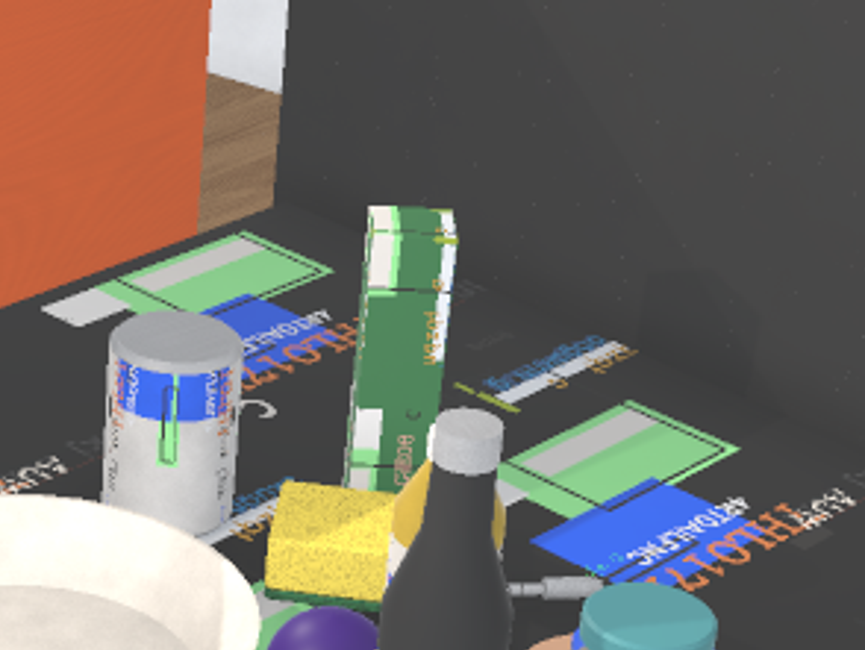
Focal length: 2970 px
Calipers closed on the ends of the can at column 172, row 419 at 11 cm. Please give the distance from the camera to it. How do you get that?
Physical span: about 11.0 cm, as given
Edge pixels: (164, 522), (178, 314)
Apparent span = sqrt((178 - 164)^2 + (522 - 314)^2) = 208 px
Depth = focal length * physical span / apparent span = 2970 * 11.0 / 208 = 157.1 cm
